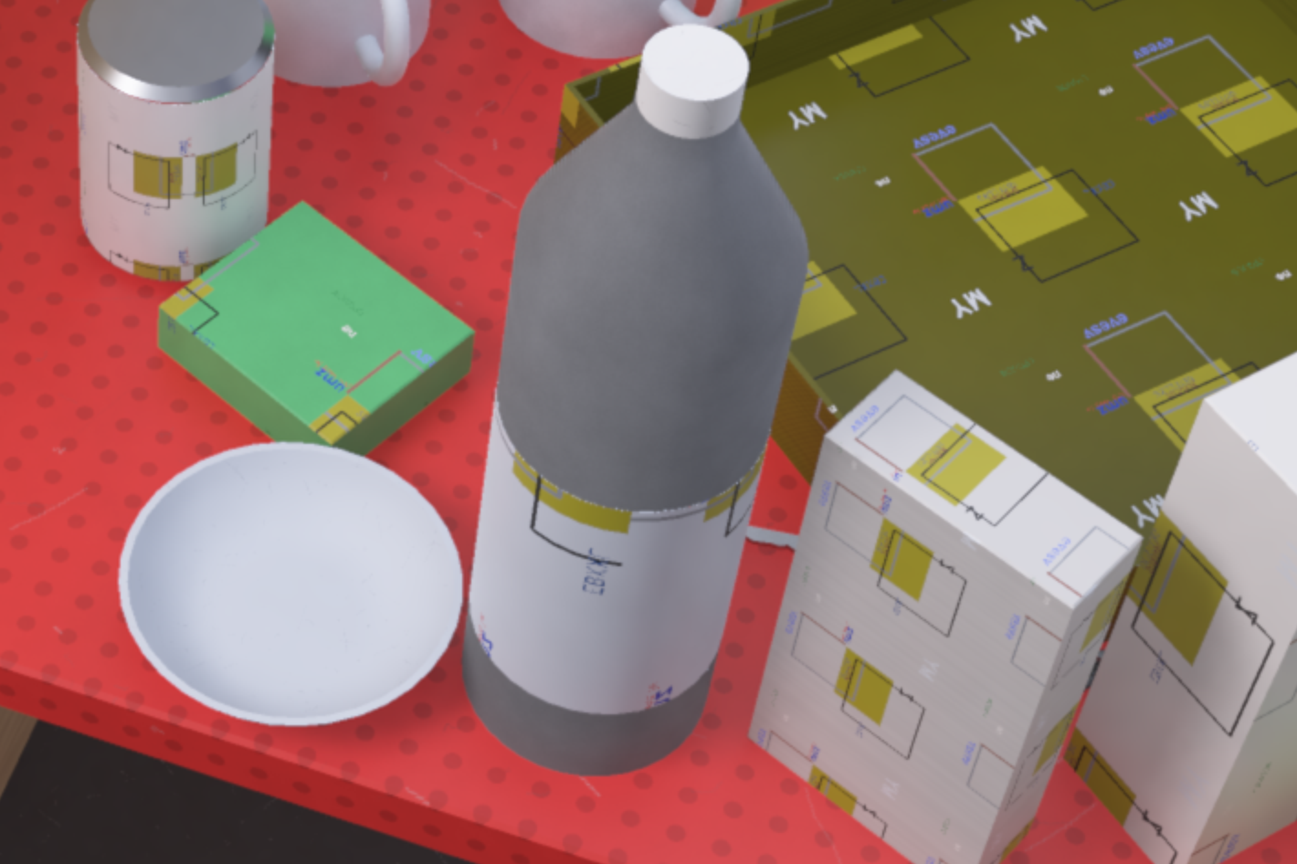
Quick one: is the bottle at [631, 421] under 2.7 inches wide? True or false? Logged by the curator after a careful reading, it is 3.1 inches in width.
False
